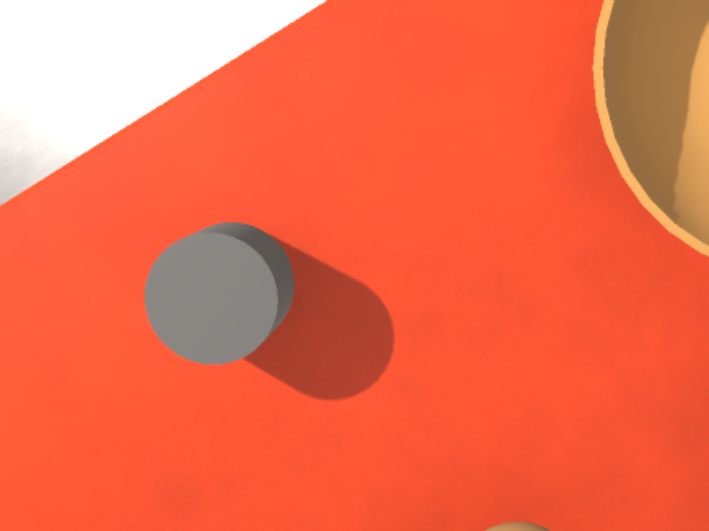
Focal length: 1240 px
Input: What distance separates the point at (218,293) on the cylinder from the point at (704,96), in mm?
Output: 169
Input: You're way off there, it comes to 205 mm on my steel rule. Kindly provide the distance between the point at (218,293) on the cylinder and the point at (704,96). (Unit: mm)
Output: 205
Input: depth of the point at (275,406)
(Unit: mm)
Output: 523
